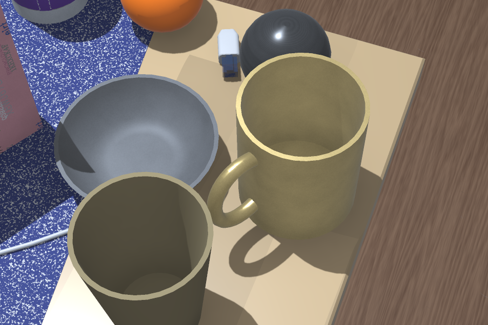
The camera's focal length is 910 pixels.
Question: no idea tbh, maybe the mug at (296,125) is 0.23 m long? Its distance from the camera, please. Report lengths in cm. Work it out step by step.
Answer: True span ≈ 12.5 cm
Opposite edges: (274, 235), (307, 53)
Span in pixels = √((307 − 274)² + (235 − 53)²) = 185 px
Depth = focal length × true span ÷ span in pixels = 910 × 12.5 ÷ 185 = 61.5 cm
